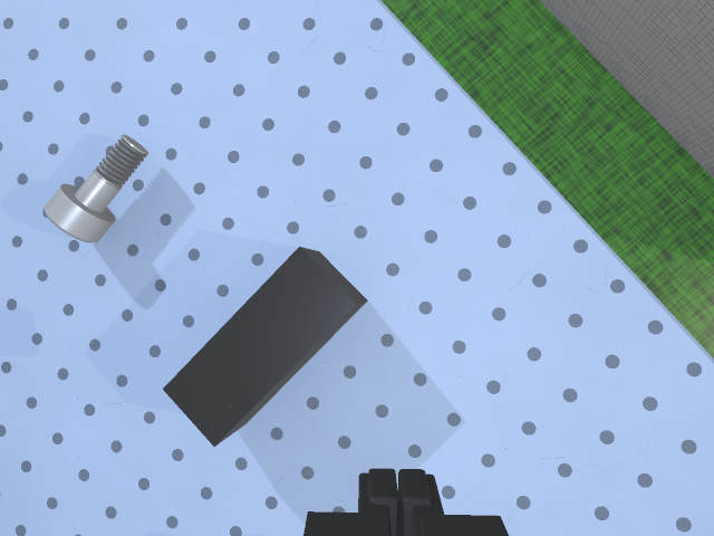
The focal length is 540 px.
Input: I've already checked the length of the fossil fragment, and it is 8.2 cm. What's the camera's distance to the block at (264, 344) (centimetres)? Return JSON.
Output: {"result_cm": 23.8}
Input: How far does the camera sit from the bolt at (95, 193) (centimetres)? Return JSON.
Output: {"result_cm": 27.1}
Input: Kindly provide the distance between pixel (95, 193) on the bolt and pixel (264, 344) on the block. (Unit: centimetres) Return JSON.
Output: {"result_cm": 12.1}
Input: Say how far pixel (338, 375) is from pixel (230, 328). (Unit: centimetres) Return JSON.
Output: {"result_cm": 6.3}
